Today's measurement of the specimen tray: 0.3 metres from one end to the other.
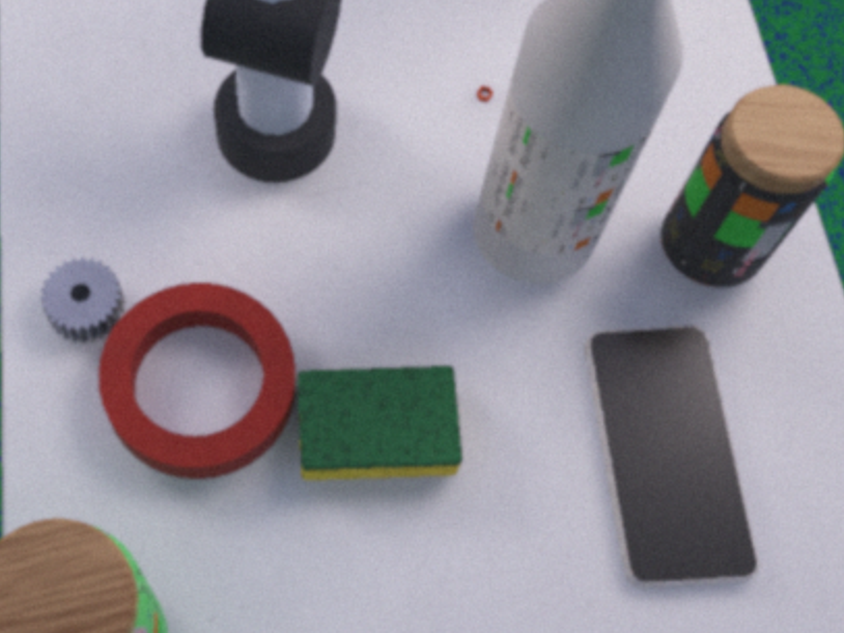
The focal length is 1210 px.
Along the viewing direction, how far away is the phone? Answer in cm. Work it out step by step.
Actual size: about 14.8 cm
Edge pixels: (648, 328), (694, 583)
Size in pixels = sqrt((694 - 648)^2 + (583 - 328)^2) = 259 px
Distance = focal length * actual size / size in pixels = 1210 * 14.8 / 259 = 69.1 cm
